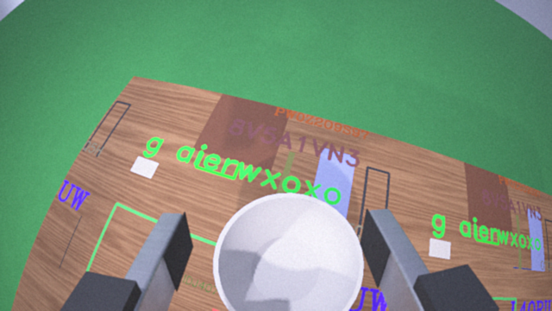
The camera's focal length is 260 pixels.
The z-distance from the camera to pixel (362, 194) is 22 centimetres.
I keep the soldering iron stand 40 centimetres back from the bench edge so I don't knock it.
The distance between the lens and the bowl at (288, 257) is 18 centimetres.
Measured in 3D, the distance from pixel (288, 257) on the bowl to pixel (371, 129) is 97 centimetres.
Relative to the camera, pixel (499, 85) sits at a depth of 136 centimetres.
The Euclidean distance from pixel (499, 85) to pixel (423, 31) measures 71 centimetres.
